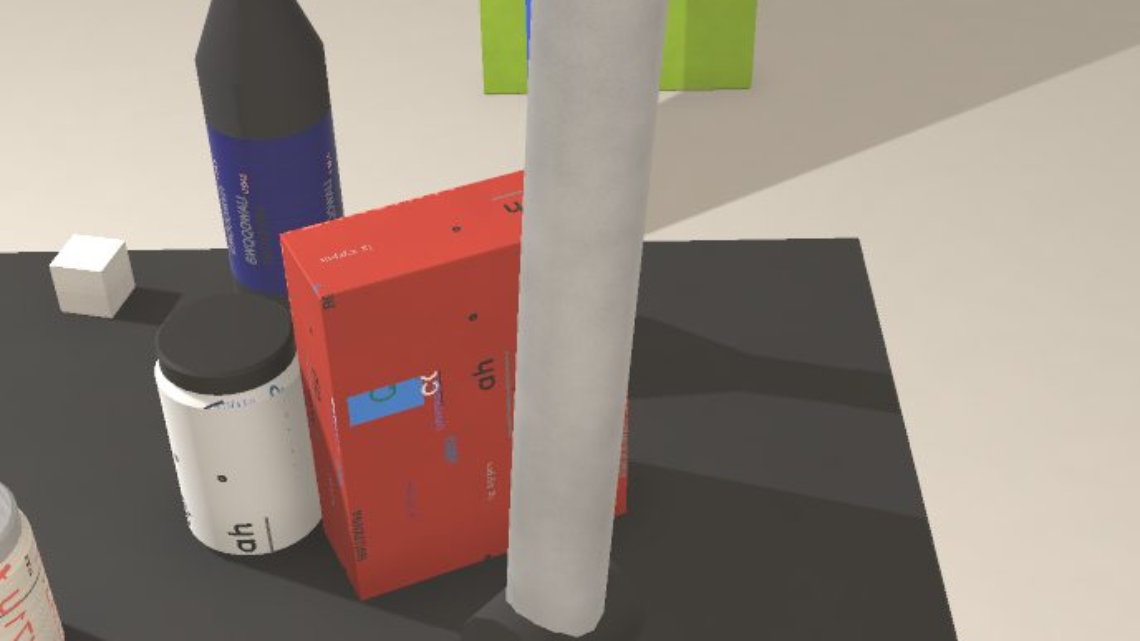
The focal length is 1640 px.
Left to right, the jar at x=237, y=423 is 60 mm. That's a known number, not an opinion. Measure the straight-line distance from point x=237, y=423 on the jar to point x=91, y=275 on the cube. about 233 mm
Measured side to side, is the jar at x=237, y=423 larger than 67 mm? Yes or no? no
